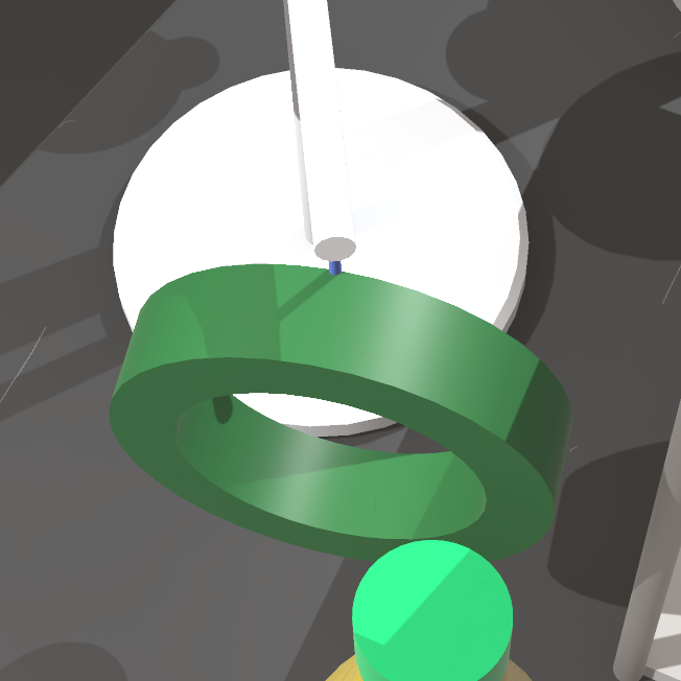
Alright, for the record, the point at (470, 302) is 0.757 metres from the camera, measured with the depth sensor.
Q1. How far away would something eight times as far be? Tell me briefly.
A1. That comes to 6.056 metres.

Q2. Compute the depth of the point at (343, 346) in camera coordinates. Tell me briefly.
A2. Depth: 0.507 metres.

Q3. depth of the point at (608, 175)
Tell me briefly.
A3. Depth: 0.799 metres.

